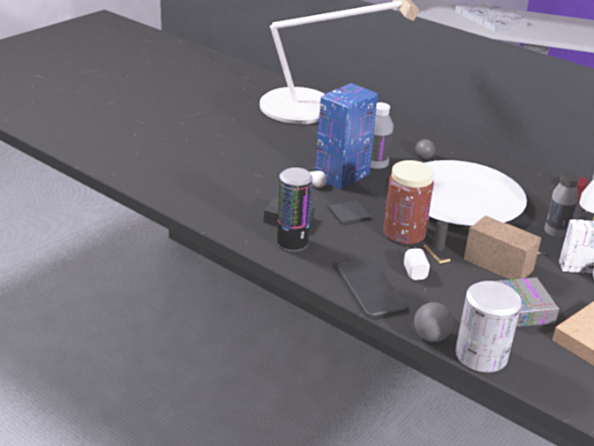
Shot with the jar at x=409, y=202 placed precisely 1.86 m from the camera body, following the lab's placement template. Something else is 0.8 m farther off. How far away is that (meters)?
2.66 m

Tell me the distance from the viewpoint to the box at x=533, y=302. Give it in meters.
1.71 m

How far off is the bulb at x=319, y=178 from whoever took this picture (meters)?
2.1 m

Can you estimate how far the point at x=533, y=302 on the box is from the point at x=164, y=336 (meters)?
1.95 m

